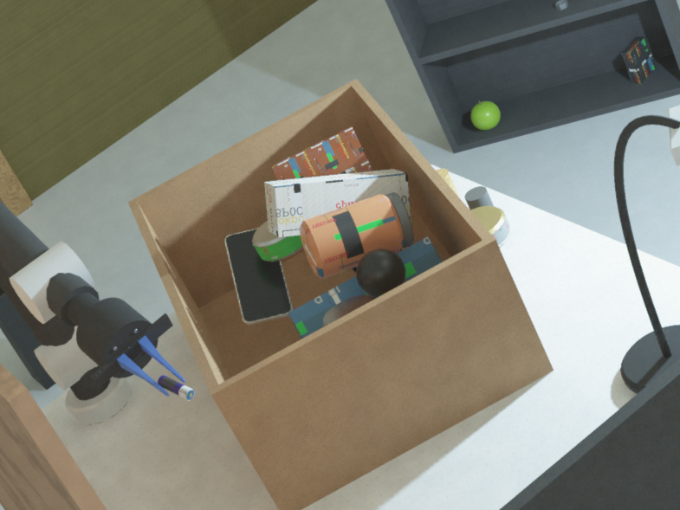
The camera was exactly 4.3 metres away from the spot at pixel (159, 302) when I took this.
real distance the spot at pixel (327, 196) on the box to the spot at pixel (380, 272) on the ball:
0.18 metres.
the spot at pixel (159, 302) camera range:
4.3 metres.
